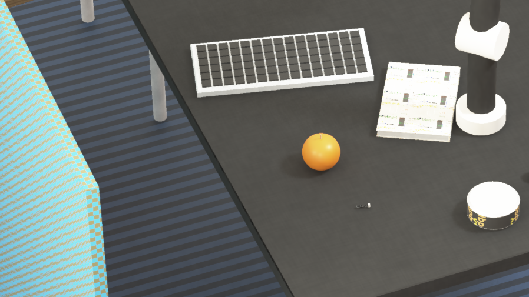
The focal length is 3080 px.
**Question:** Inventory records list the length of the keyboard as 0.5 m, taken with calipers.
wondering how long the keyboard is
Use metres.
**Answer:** No need to estimate: it's 0.5 m.

